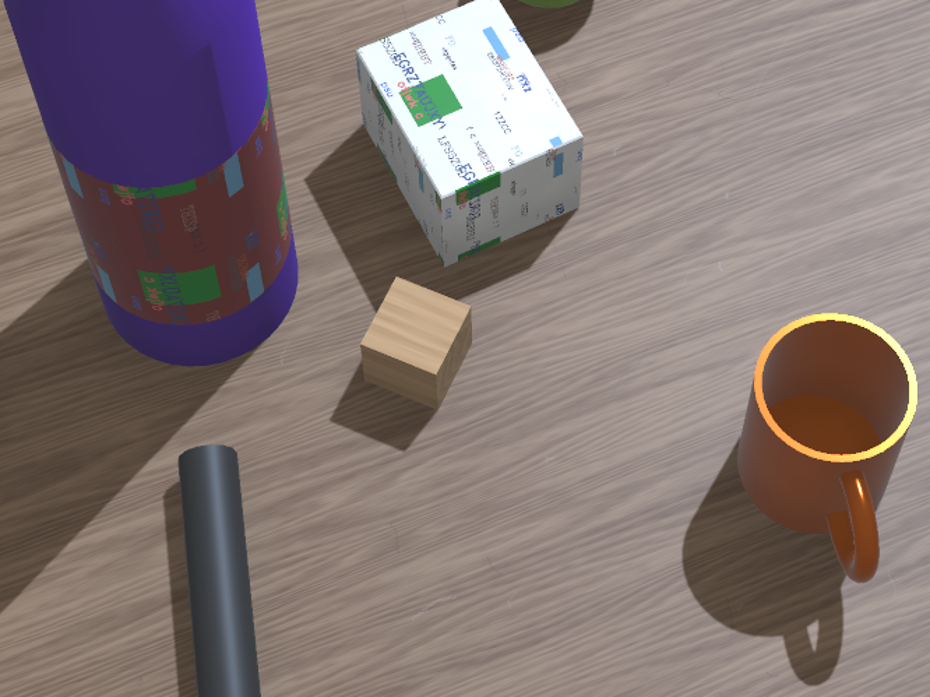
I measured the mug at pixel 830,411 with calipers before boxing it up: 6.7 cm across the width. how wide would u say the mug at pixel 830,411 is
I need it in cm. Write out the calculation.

Actual size ≈ 6.7 cm (given)
So the width is 6.7 cm.
